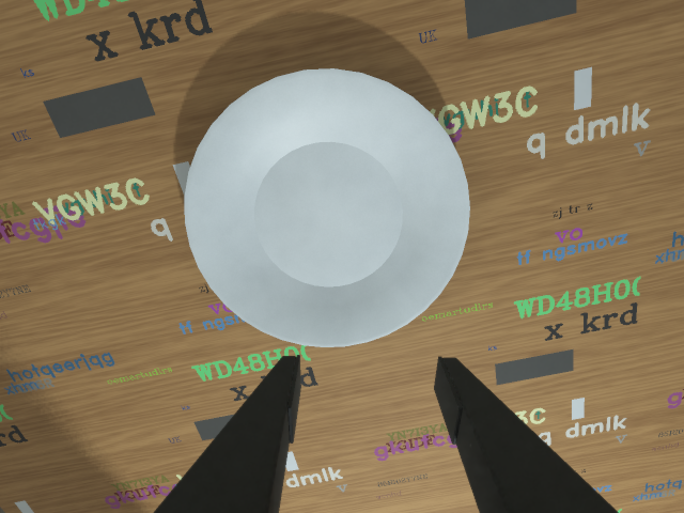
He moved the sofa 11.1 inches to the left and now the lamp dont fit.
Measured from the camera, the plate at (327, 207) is 9.1 inches away.
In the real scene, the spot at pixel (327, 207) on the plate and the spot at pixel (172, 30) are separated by 5.2 inches, point to point.
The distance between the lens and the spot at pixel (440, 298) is 10.2 inches.
